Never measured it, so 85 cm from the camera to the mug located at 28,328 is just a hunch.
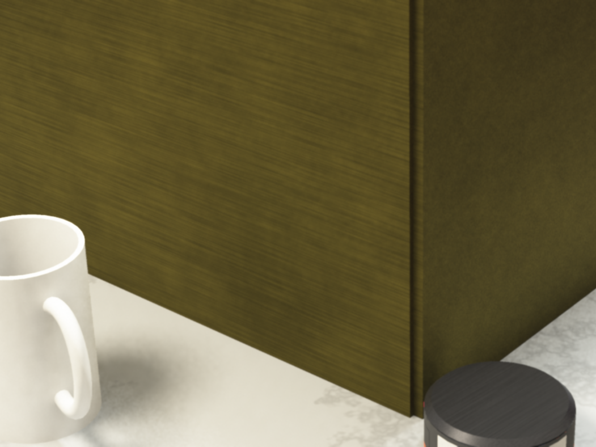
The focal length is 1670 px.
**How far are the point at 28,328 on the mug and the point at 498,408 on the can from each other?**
26.7 cm

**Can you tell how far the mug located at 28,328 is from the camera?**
93.7 cm

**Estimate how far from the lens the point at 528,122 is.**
97.6 cm

